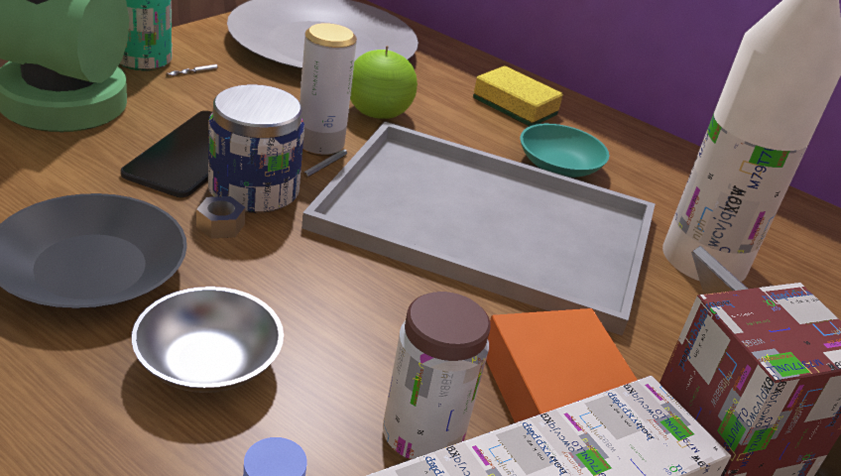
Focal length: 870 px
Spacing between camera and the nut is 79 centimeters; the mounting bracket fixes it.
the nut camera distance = 79 centimeters
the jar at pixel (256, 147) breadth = 8.7 centimeters
